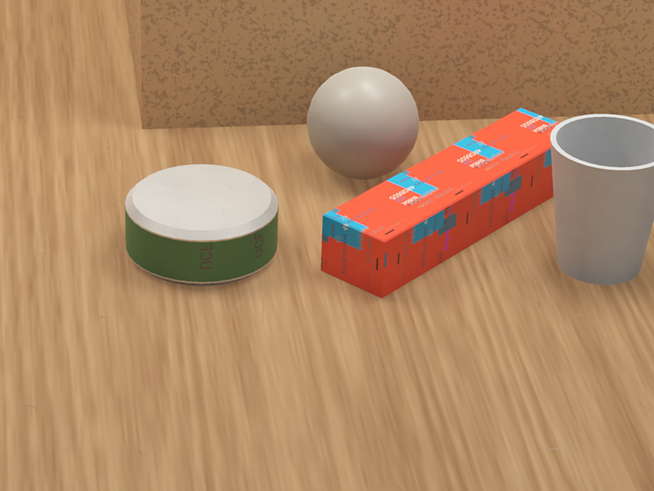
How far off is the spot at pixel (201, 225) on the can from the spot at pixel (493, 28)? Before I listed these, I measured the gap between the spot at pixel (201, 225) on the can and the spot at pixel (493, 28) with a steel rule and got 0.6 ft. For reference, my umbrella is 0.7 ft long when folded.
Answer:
I get 0.6 ft.
